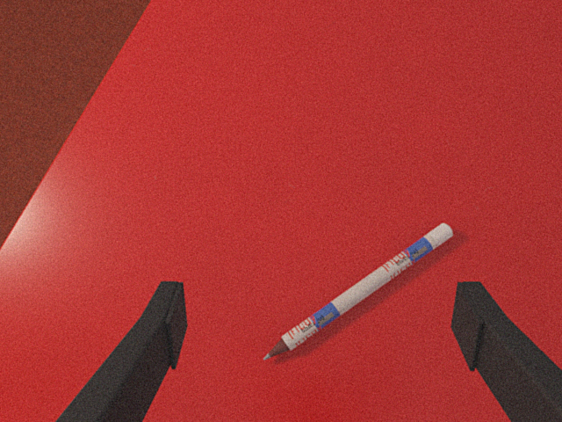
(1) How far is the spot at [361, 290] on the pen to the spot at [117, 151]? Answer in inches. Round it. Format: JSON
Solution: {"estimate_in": 7}
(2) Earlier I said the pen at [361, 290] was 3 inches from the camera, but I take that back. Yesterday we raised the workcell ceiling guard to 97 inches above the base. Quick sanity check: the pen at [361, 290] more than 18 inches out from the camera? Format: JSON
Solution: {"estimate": false}
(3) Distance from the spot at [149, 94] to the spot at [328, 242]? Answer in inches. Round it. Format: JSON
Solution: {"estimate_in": 6}
